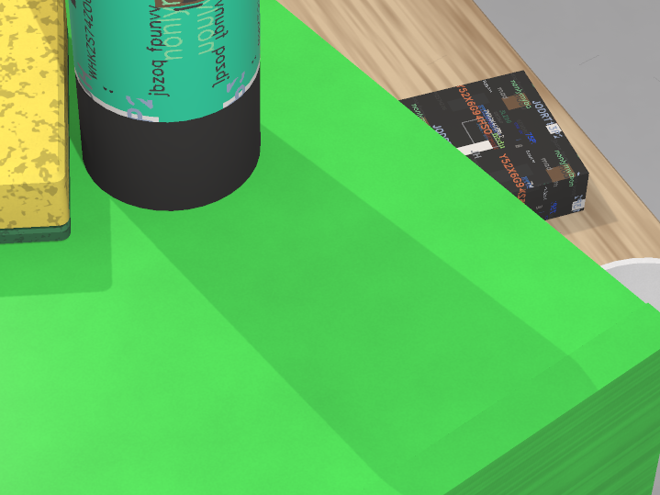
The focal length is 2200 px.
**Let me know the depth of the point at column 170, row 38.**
About 66.6 centimeters.

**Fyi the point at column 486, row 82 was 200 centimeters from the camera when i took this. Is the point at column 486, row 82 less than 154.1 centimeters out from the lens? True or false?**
False.

